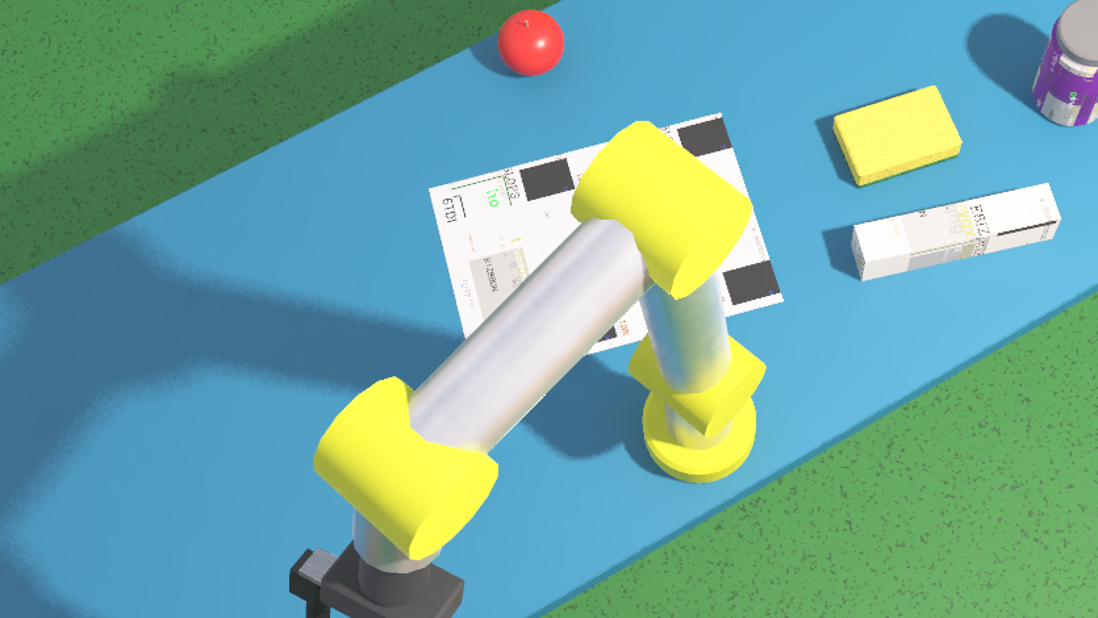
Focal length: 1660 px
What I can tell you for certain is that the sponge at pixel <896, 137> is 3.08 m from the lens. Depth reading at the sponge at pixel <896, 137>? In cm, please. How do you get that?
Depth = 308.0 cm (as stated)
There's nothing to calculate: the depth is 308.0 cm.
